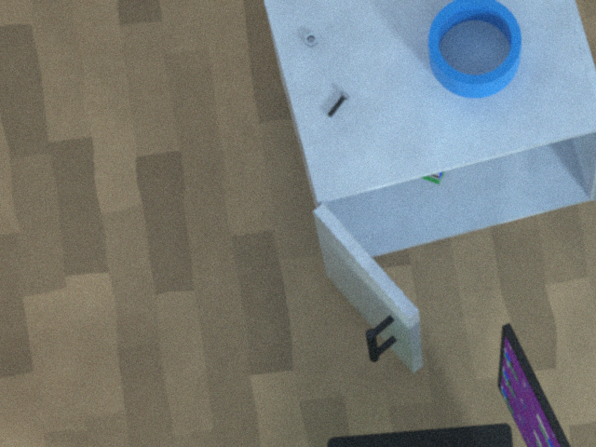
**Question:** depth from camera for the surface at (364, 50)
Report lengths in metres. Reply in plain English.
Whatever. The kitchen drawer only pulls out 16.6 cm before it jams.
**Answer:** 2.66 metres or so.

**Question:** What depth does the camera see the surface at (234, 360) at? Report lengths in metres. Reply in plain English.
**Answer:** Somewhere near 2.88 metres.

